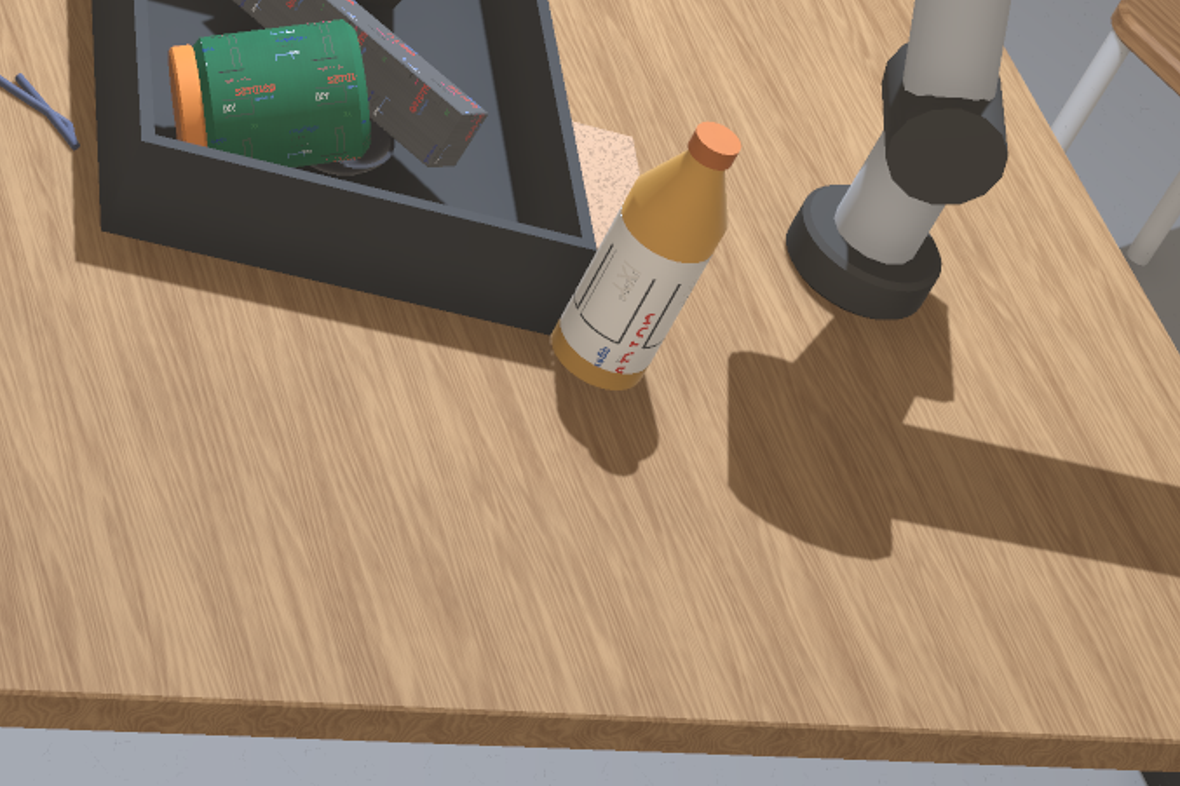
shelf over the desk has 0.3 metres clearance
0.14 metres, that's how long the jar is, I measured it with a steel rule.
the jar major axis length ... 0.14 metres.
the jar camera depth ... 2.77 metres.
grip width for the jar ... 0.1 metres.
